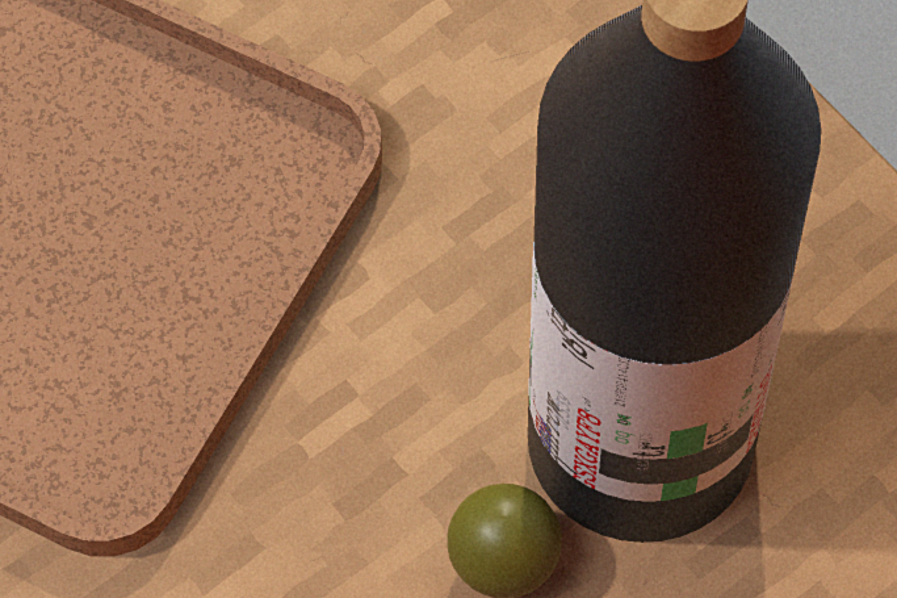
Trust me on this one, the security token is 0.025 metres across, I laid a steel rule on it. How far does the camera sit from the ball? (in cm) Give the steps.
Actual size: about 4.2 cm
Edges: (463, 500), (544, 581)
Apparent size = sqrt((544 - 463)^2 + (581 - 500)^2) = 115 px
Focal length: about 2830 px
Depth = focal length * actual size / apparent size = 2830 * 4.2 / 115 = 103.4 cm
